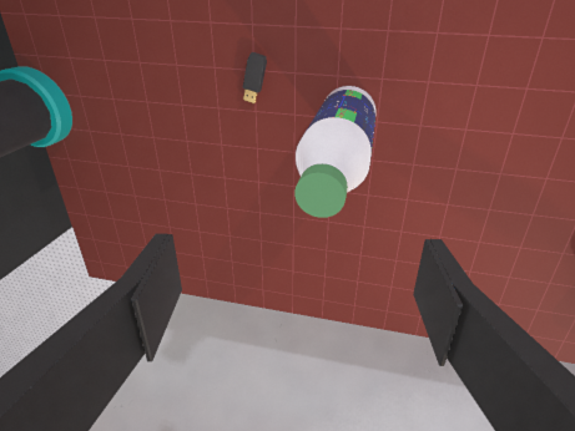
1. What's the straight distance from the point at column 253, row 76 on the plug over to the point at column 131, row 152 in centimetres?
18.9 cm.
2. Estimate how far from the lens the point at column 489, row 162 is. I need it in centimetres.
34.3 cm.
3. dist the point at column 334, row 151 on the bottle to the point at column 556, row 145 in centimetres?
23.6 cm.
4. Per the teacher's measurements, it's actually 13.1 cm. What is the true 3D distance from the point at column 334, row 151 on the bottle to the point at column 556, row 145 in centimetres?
13.1 cm.
